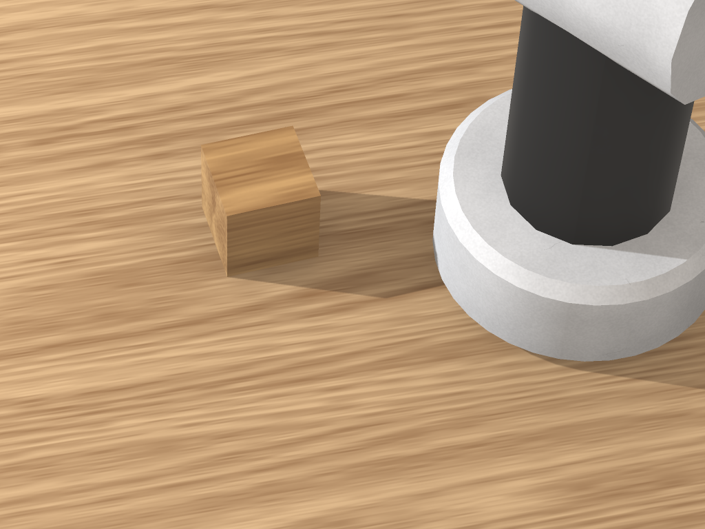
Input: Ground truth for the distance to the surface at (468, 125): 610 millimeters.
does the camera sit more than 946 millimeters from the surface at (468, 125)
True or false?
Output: false
